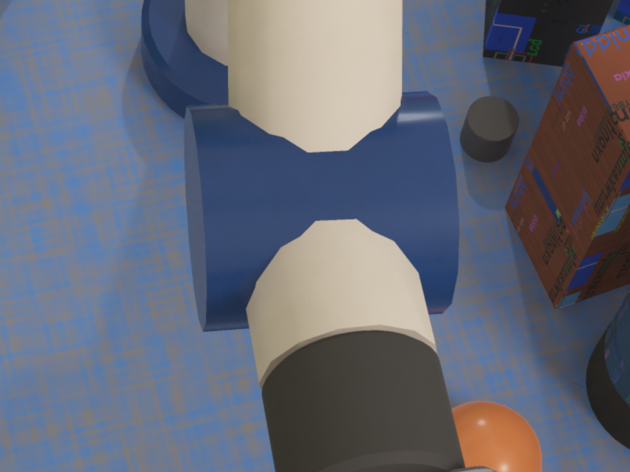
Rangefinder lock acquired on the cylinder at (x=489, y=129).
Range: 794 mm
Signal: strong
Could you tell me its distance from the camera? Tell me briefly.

Using the given value, 794 mm.

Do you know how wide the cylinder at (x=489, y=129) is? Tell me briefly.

22 mm wide.

